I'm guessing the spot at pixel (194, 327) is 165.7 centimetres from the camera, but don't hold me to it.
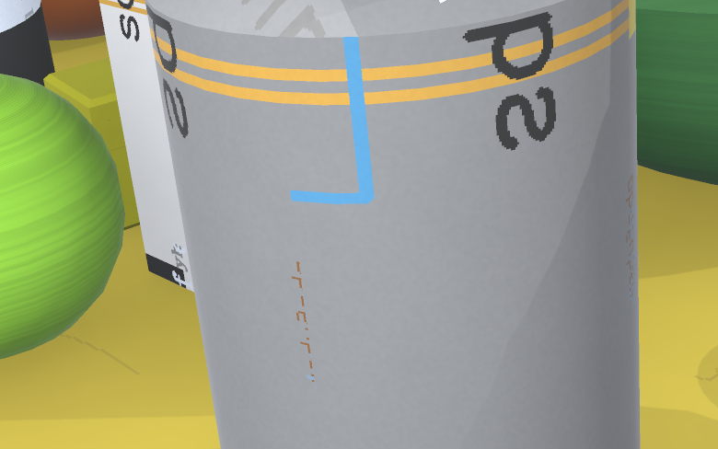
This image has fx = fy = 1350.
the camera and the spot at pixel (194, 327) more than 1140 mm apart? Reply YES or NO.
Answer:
NO
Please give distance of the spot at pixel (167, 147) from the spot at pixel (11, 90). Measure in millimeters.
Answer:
36
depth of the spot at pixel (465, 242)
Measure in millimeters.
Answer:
158
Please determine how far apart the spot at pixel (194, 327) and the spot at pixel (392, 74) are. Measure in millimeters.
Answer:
162
